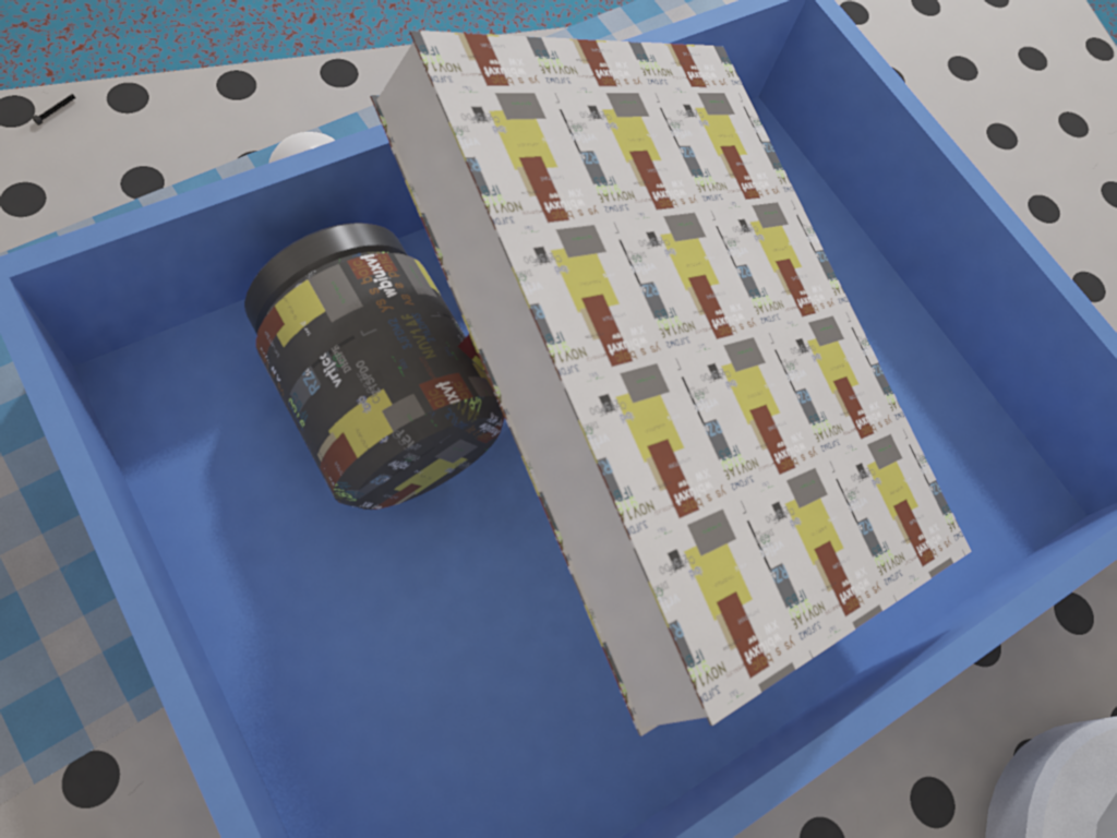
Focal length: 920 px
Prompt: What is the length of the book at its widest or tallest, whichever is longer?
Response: 228 mm

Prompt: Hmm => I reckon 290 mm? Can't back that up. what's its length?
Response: 228 mm

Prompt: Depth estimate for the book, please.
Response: 300 mm

